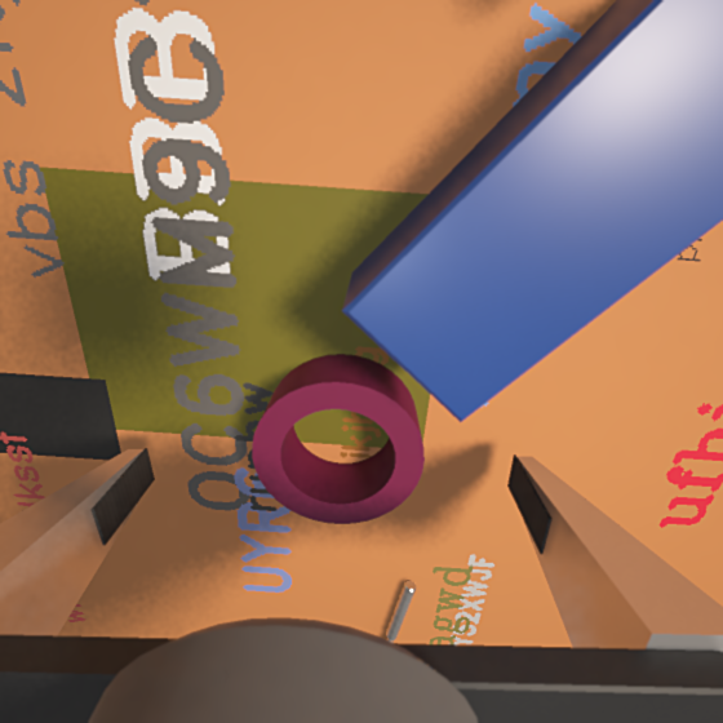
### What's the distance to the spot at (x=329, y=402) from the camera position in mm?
101

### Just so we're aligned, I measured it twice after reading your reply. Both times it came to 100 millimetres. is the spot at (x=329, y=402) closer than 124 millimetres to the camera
Yes

